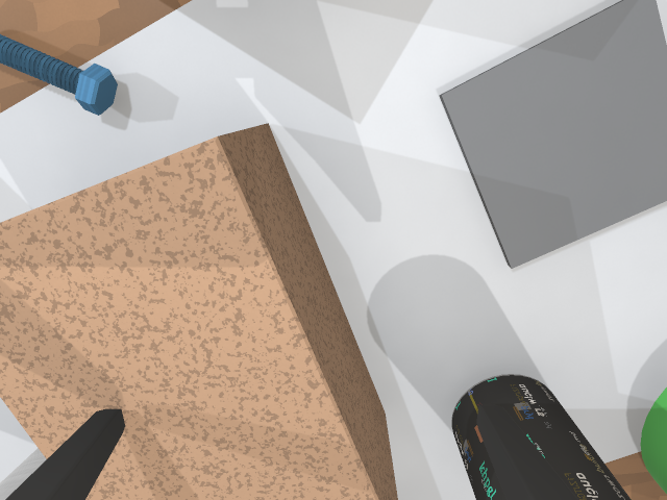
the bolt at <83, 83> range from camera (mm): 154
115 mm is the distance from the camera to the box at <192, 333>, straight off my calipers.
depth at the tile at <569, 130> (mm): 165
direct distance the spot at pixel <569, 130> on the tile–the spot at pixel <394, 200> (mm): 72
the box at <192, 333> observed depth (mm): 115
